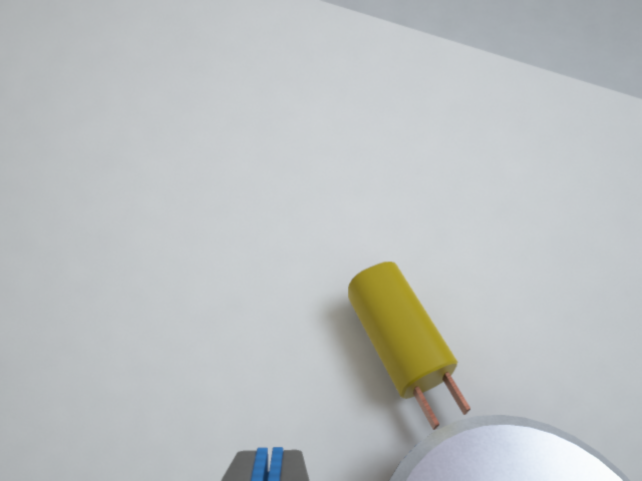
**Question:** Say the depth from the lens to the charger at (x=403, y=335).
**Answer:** Maybe 17 centimetres.

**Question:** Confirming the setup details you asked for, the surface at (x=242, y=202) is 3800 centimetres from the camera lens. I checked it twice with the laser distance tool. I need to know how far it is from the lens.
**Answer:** About 25 centimetres, going by the photo. Is 3800 centimetres a typo?

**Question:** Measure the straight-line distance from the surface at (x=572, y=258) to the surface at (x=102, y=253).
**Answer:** 22 centimetres

